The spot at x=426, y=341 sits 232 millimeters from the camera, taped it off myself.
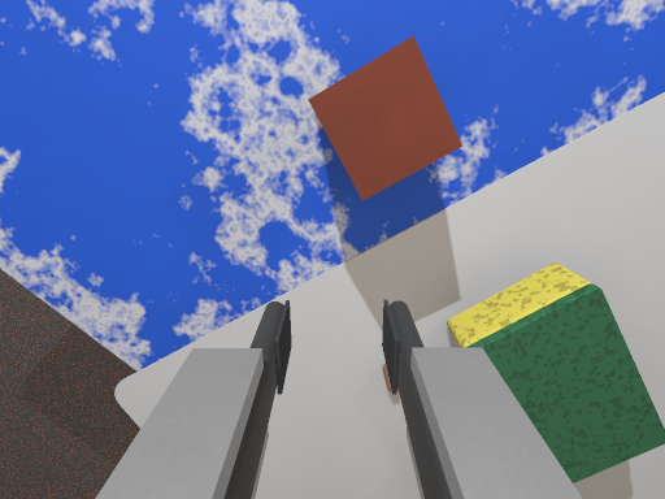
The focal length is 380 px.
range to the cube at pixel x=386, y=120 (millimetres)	151
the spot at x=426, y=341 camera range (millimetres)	232
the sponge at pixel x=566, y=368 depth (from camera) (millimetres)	194
